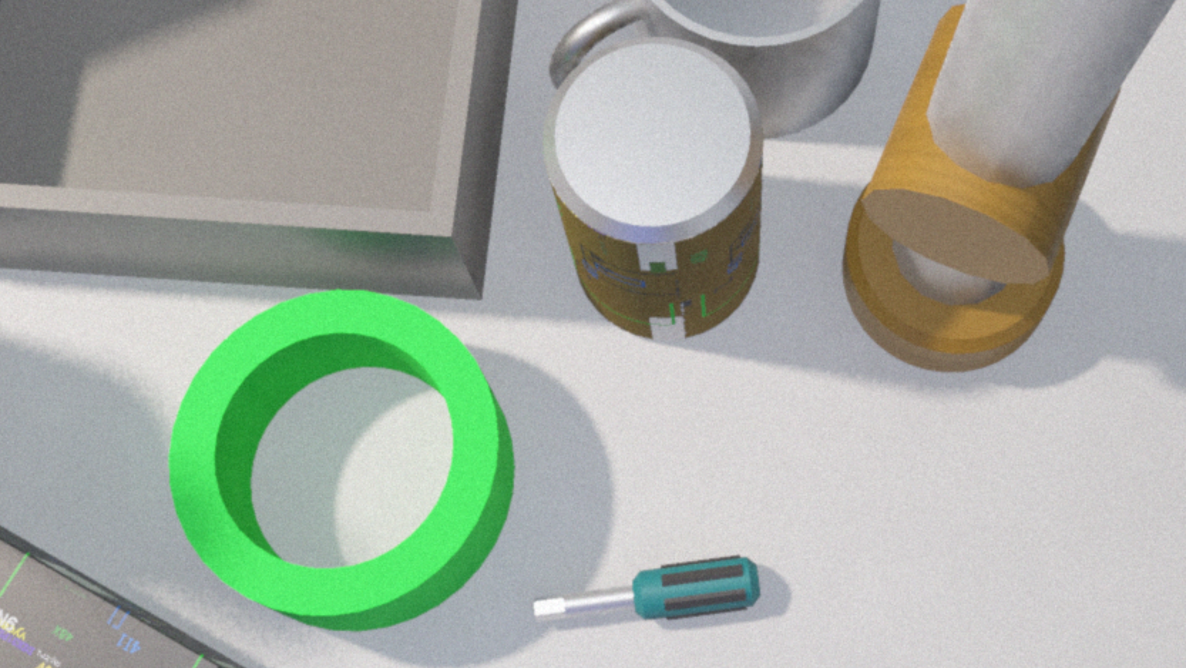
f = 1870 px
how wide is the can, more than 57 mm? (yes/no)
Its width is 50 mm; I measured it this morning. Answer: No
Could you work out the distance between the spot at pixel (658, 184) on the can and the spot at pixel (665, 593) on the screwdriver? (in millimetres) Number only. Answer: 121
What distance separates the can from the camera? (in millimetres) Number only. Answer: 448
